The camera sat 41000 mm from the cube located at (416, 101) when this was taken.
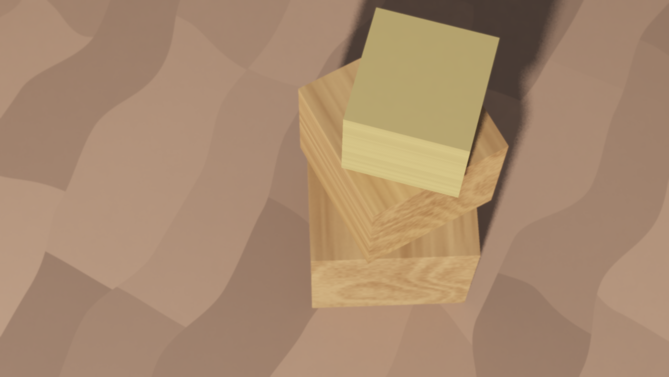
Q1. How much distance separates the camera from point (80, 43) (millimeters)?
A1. 442 mm

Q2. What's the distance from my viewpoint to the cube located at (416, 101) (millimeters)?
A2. 41000 mm can't be right. It looks like about 314 mm.

